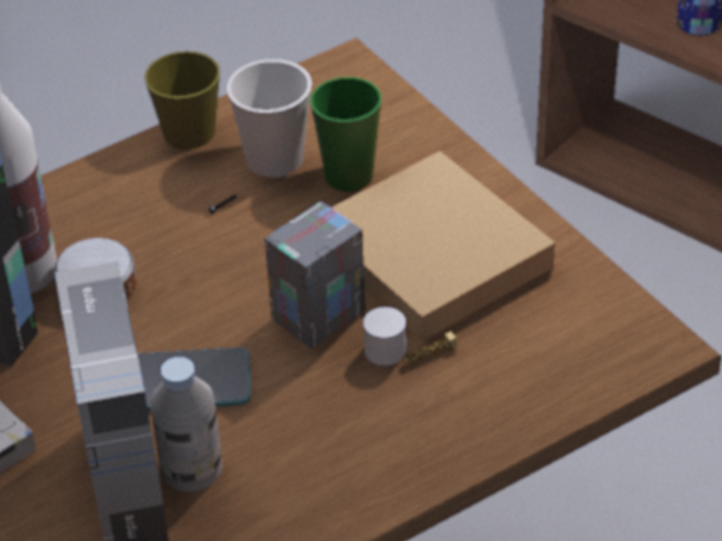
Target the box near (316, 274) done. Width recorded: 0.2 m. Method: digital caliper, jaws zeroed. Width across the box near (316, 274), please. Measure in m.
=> 0.2 m.
